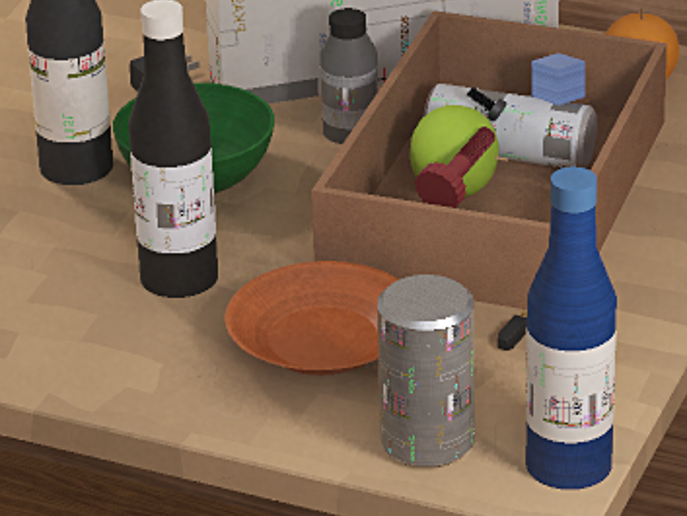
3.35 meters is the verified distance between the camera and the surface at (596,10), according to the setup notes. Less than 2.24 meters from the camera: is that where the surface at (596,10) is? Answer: Nope.
